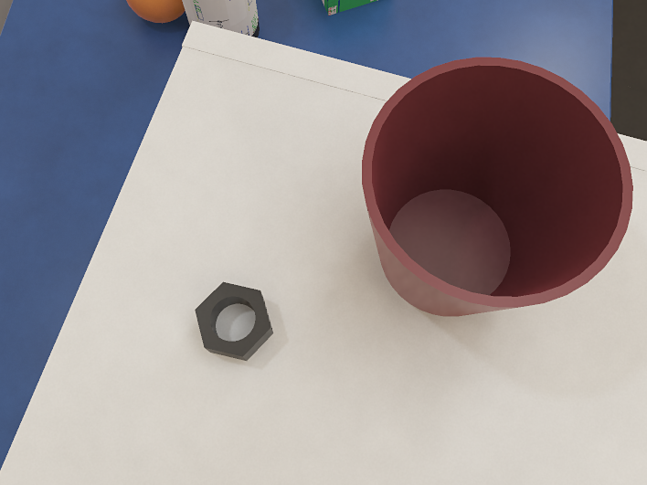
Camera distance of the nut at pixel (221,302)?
Approximately 9.7 inches
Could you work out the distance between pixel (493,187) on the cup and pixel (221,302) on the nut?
Approximately 4.6 inches
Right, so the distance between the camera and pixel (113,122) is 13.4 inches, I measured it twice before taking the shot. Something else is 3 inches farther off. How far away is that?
16.4 inches
